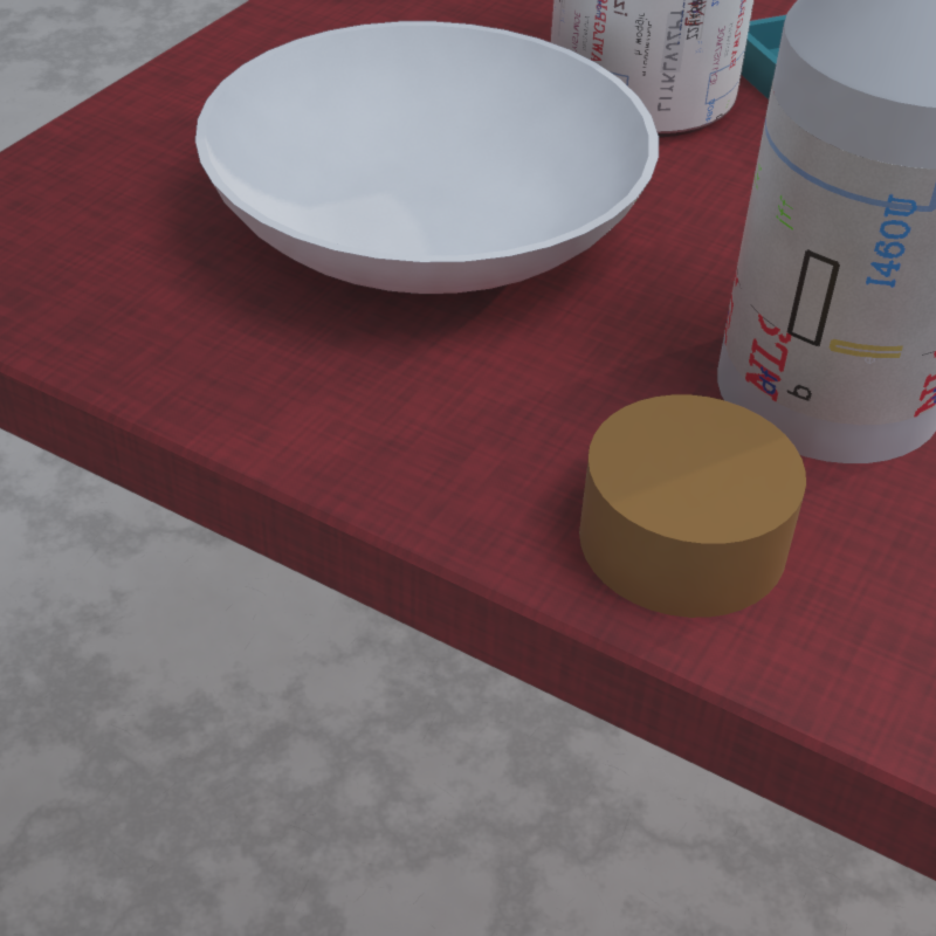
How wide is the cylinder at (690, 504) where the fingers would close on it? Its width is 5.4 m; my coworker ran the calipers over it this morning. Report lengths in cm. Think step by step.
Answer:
5.4 m can't be right, so I'll go by the picture.
Distance from the camera ≈ 37.3 cm
Endpoints: (586, 480), (794, 532)
Size in pixels = sqrt((794 - 586)^2 + (532 - 480)^2) = 214 px
Focal length ≈ 1470 px
Actual size = distance from the camera * size in pixels / focal length = 37.3 * 214 / 1470 = 5.4 cm
